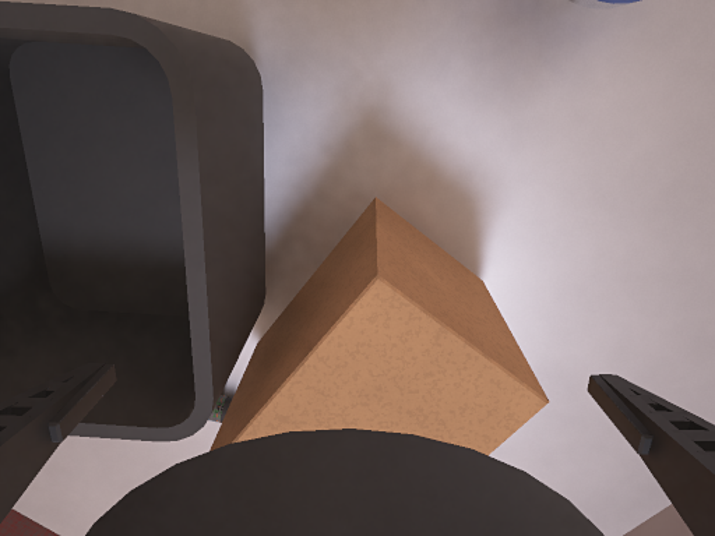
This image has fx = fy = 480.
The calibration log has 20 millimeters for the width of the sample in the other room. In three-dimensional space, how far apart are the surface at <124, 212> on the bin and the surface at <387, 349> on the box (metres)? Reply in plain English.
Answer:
About 0.157m, straight-line.
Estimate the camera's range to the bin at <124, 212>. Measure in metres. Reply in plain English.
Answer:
It's about 0.23m away.
